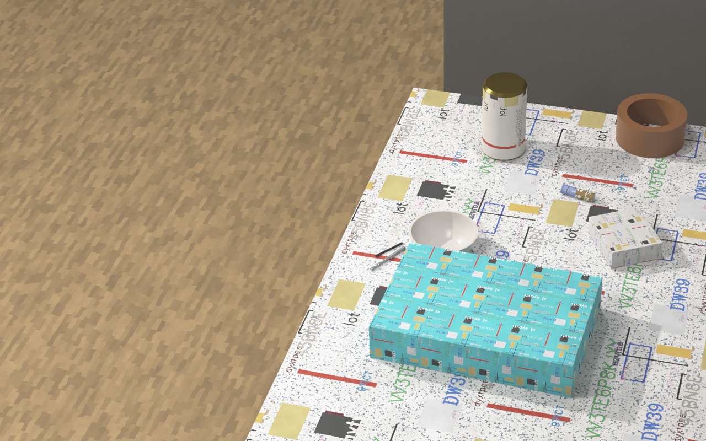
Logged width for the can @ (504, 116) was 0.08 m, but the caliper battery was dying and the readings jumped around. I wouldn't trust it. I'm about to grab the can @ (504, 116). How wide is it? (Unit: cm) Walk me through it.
Depth ≈ 248.1 cm
Opposite edges: (482, 116), (525, 117)
Span in pixels = √((525 − 482)² + (117 − 116)²) = 43 px
Focal length ≈ 1660 px
True span = depth × span in pixels ÷ focal length = 248.1 × 43 ÷ 1660 = 6.4 cm
